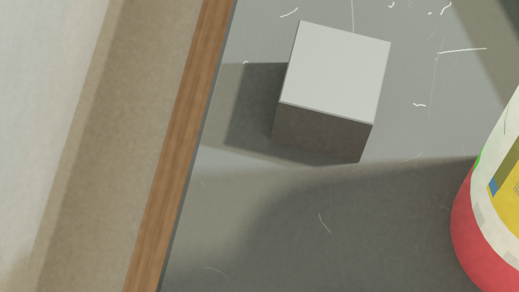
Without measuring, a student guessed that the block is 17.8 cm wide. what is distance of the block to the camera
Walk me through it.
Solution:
Actual size ~ 4.1 cm
Opposite edges: (284, 79), (378, 102)
Size in pixels = sqrt((378 - 284)**2 + (102 - 79)**2) = 97 px
Focal length ~ 1380 px
Distance = focal length * actual size / size in pixels = 1380 * 4.1 / 97 = 58.3 cm
